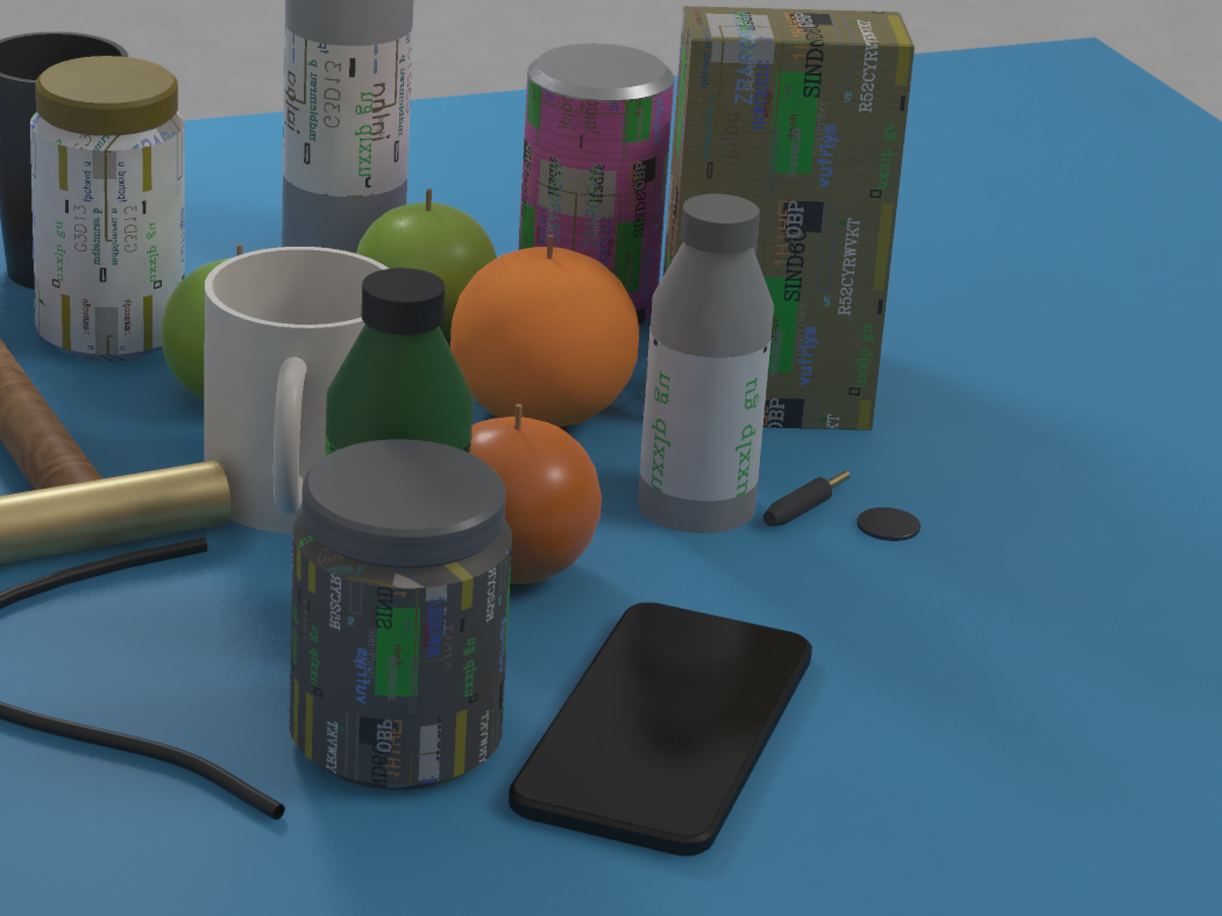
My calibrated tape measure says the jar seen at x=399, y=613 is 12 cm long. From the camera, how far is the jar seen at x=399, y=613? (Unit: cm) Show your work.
Actual size: about 12.0 cm (given)
Edge pixels: (397, 789), (404, 440)
Size in the image = sqrt((404 - 397)^2 + (789 - 440)^2) = 349 px
Focal length: about 3180 px
Depth = focal length * actual size / size in the image = 3180 * 12.0 / 349 = 109.3 cm
